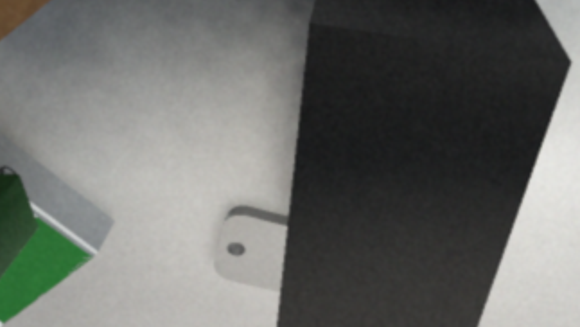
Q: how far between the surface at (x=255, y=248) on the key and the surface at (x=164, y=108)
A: Estimated: 3.7 centimeters.
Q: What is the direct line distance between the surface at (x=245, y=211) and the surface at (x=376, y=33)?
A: It comes to 7 centimeters.
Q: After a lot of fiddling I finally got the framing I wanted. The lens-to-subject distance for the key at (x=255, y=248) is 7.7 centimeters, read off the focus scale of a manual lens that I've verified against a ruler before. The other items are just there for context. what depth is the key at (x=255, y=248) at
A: It's 7.7 centimeters.
